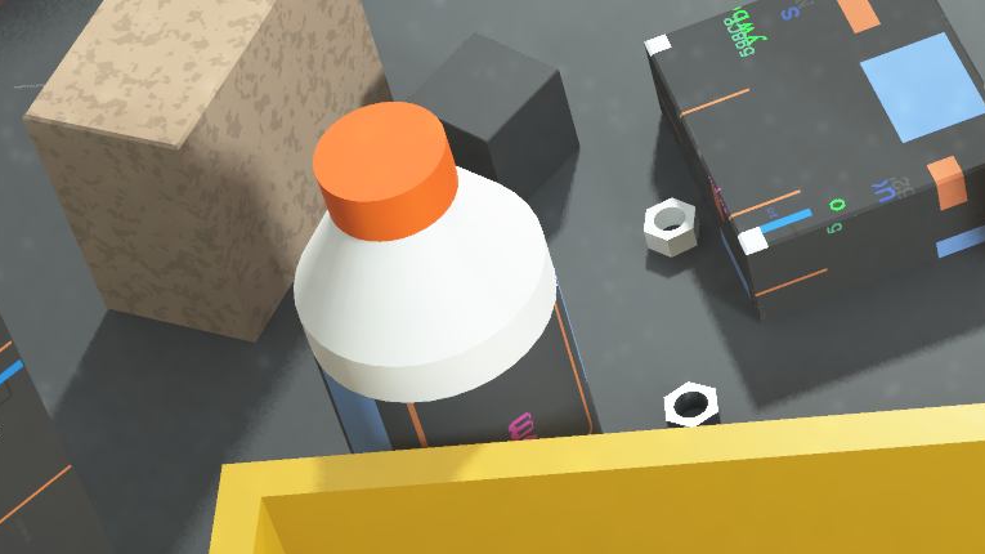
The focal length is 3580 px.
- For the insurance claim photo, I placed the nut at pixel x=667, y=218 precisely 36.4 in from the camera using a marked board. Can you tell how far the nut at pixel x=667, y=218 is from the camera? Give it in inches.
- The camera is 36.4 in from the nut at pixel x=667, y=218.
